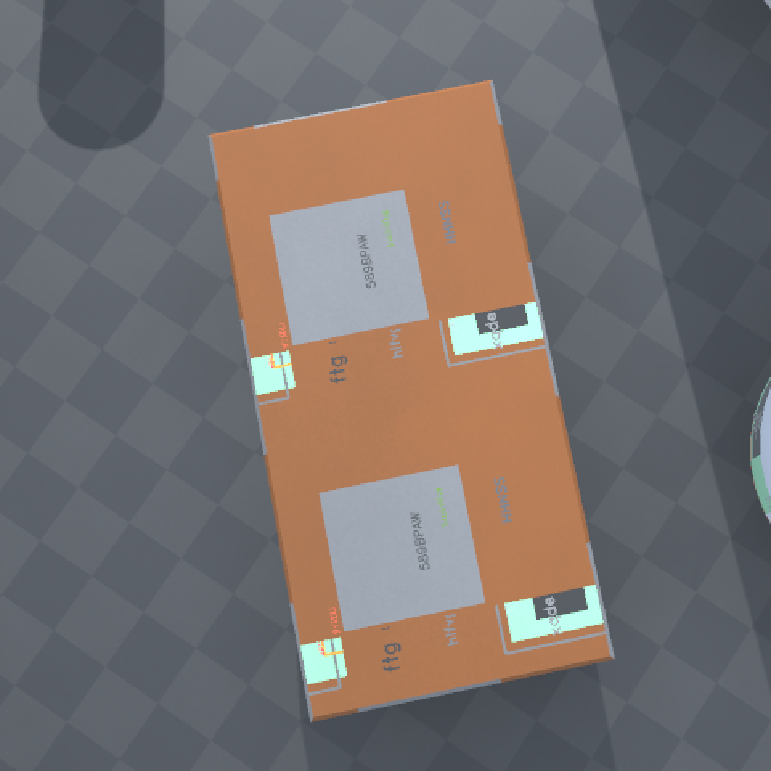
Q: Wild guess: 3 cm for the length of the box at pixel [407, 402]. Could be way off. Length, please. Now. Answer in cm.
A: 12 cm
